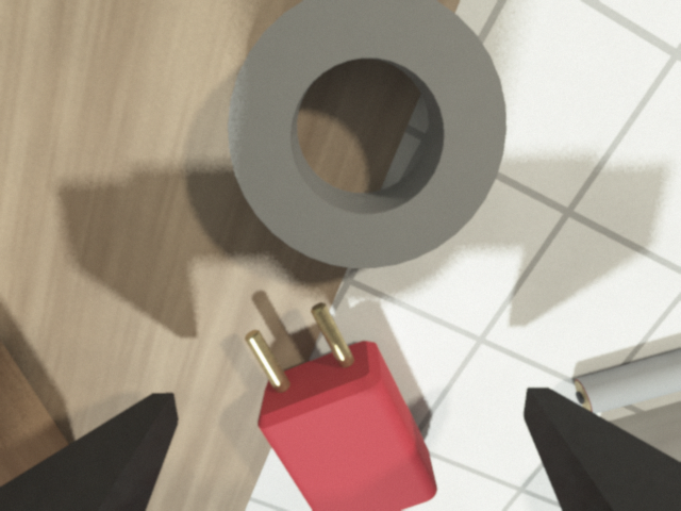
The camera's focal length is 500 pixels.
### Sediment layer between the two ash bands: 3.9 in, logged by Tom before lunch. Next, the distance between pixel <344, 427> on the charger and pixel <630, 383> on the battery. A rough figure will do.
Just about 3 in.

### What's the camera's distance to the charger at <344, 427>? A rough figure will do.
The camera is 5 in from the charger at <344, 427>.

